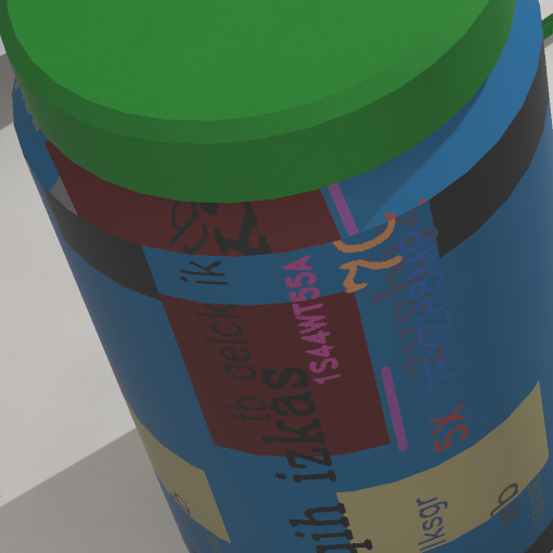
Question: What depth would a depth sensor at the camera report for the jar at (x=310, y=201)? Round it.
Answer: 24 centimetres

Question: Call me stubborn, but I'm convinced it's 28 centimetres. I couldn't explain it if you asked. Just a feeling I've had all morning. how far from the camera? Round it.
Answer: 24 centimetres

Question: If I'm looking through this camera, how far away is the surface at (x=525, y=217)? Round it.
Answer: 26 centimetres

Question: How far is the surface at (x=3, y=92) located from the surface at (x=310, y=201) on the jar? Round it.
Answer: 21 centimetres

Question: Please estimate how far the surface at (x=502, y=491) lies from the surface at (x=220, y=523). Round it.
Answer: 5 centimetres

